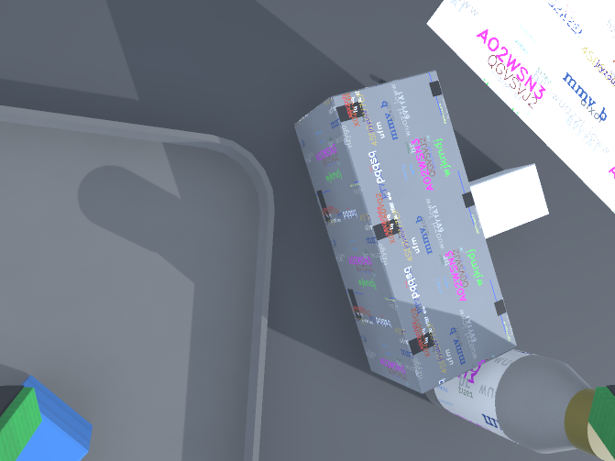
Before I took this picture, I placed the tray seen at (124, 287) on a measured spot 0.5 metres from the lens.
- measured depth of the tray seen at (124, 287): 0.5 metres
